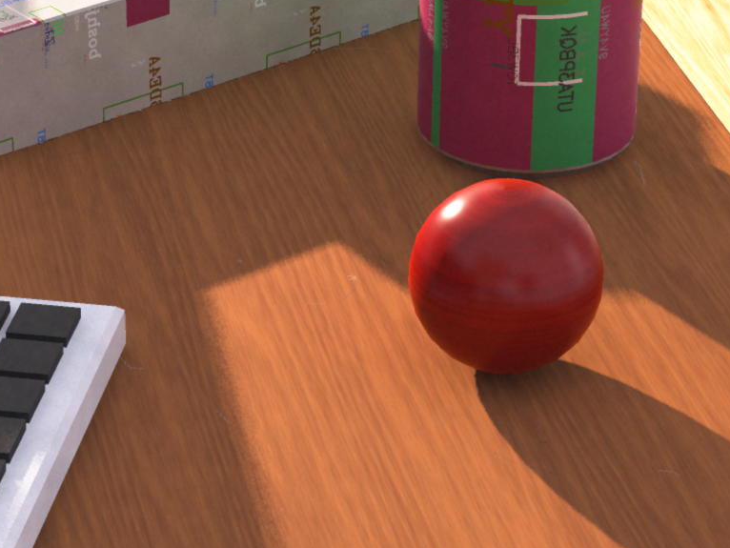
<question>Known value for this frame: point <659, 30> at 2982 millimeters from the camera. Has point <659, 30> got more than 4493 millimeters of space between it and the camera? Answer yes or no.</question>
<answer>No.</answer>
